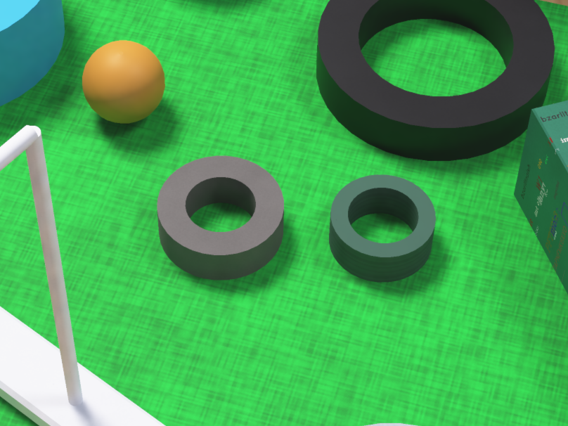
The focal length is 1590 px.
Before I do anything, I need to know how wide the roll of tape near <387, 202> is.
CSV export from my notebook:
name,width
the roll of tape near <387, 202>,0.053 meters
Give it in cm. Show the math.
Actual span ≈ 5.3 cm (your figure)
Answer: 5.3 cm
